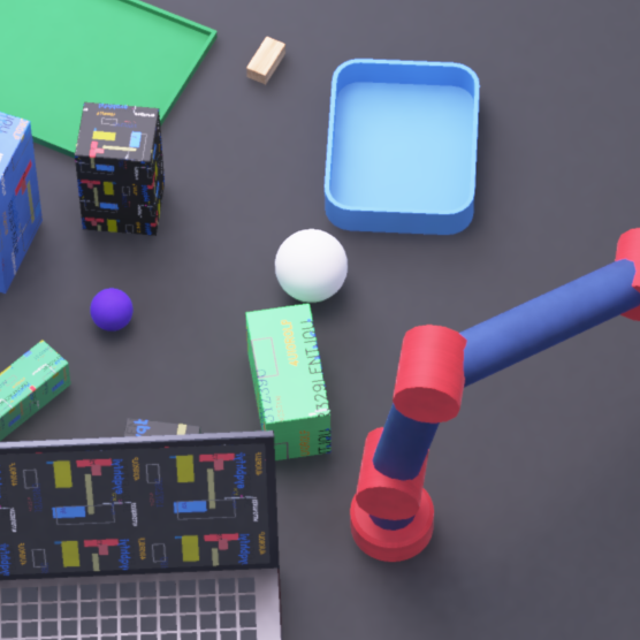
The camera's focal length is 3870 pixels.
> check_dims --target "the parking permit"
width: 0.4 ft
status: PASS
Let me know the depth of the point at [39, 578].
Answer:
12.3 ft
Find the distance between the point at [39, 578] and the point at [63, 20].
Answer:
2.2 ft
